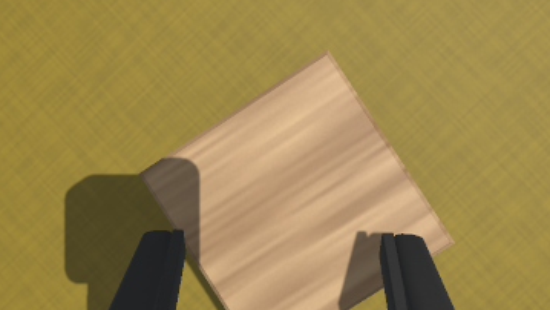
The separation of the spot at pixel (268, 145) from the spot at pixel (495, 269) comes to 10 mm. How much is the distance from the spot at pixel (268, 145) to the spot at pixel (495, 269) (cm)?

That 10 mm doesn't fit this picture. I'd estimate 10.2 cm.

